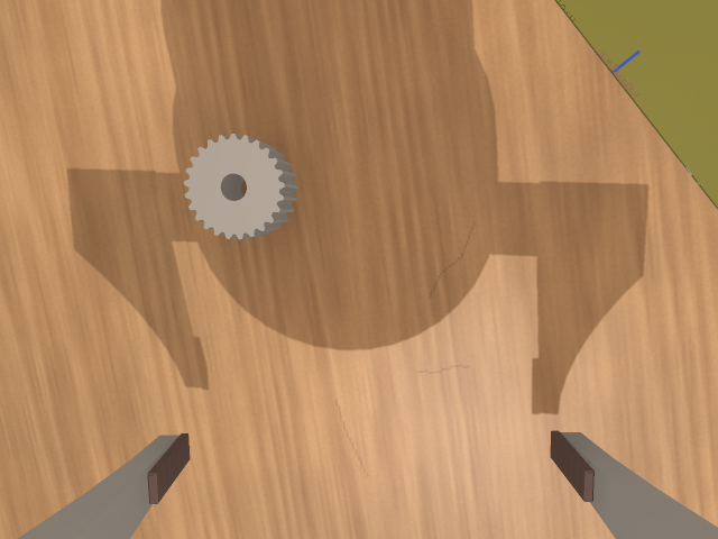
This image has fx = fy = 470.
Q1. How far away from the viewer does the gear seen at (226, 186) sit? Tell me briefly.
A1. The gear seen at (226, 186) has a depth from the camera of 124 mm.

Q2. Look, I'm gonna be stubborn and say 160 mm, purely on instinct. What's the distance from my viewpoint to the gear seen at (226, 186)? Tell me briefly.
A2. Relative to the camera, the gear seen at (226, 186) sits at a depth of 124 mm.

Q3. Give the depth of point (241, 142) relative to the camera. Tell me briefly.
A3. In camera coordinates, point (241, 142) has a depth of 119 mm.

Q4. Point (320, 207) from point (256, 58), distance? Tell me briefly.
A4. Taking depth into account, point (320, 207) and point (256, 58) are 44 mm apart.

